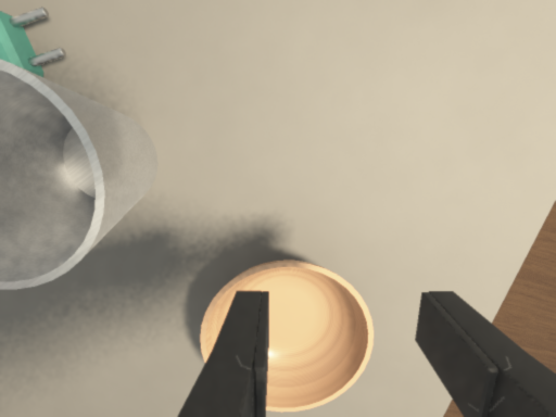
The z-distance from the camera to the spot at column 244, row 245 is 0.194 m.
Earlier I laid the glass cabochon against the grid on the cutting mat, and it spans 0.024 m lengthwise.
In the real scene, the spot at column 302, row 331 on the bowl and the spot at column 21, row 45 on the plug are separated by 0.227 m, point to point.
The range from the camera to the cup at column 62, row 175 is 0.172 m.
